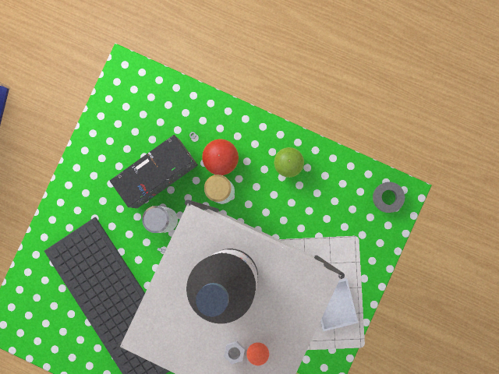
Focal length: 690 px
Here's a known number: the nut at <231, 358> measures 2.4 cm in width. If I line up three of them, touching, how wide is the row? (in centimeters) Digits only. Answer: 7.2
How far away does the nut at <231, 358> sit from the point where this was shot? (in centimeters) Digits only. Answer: 82
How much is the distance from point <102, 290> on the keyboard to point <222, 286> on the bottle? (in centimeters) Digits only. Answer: 75
